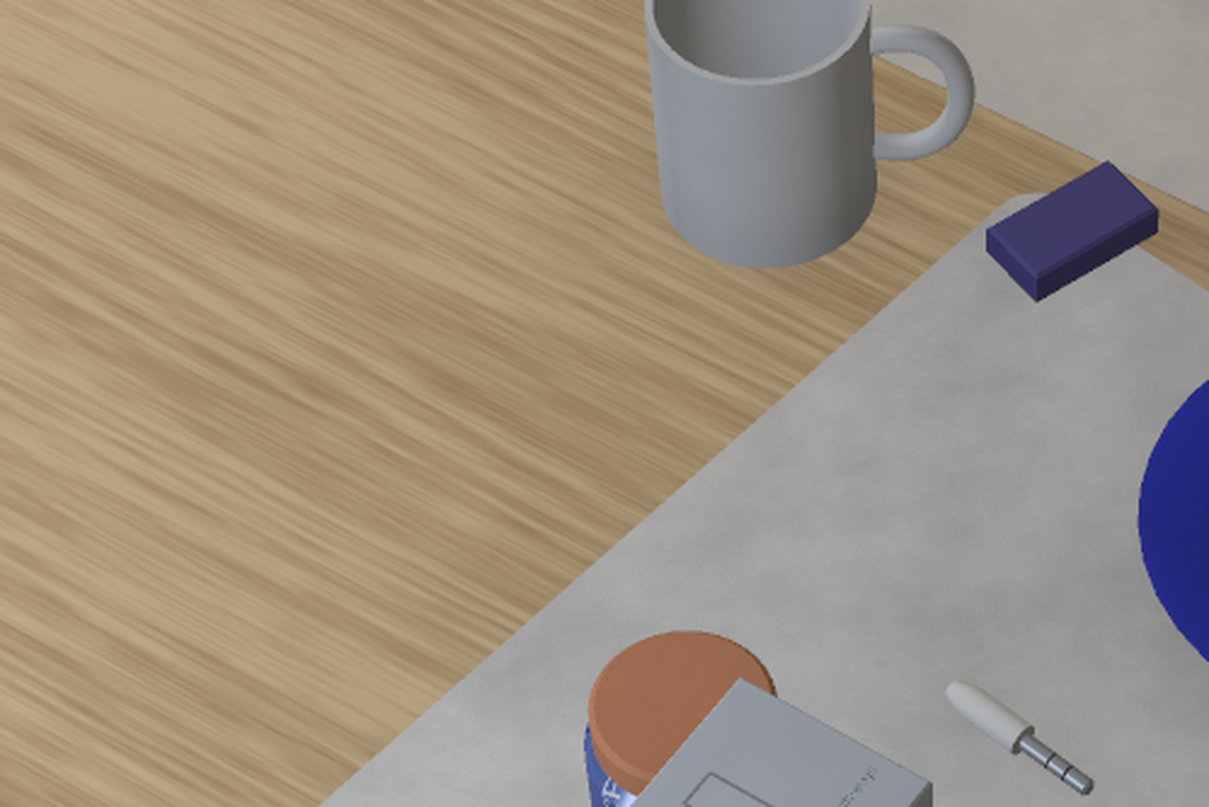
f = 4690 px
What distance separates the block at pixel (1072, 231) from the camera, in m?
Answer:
approx. 1.7 meters
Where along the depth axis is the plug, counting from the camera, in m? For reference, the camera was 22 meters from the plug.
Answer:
It looks closer to 1.58 meters, so I'd double-check that 22 meters.
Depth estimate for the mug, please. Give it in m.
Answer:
approx. 1.66 meters
